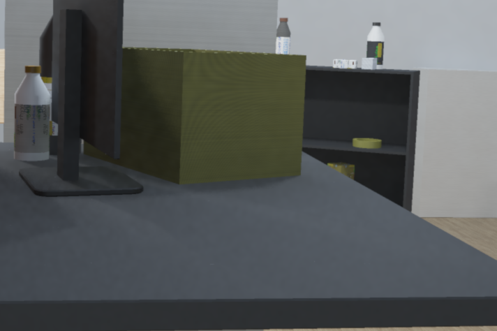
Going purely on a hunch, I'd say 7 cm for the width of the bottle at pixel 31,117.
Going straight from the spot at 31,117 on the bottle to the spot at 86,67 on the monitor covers 34 cm.
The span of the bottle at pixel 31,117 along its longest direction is 18 cm.
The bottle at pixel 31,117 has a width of 6 cm.
